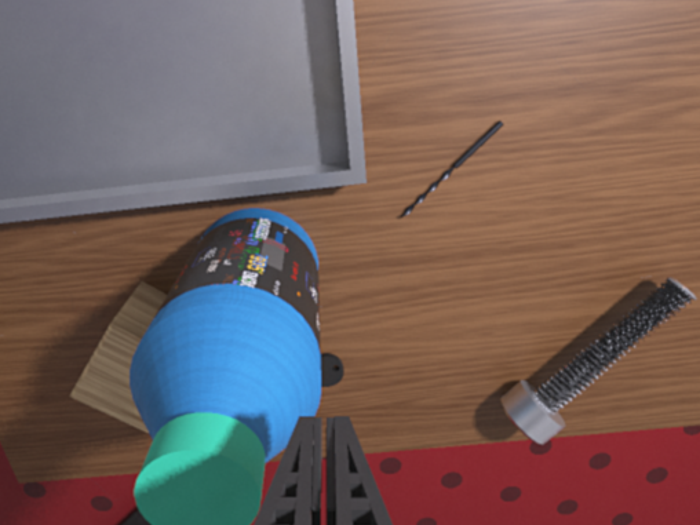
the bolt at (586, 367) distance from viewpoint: 0.26 m
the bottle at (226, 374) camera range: 0.134 m
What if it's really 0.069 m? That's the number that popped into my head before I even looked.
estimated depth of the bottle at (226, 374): 0.134 m
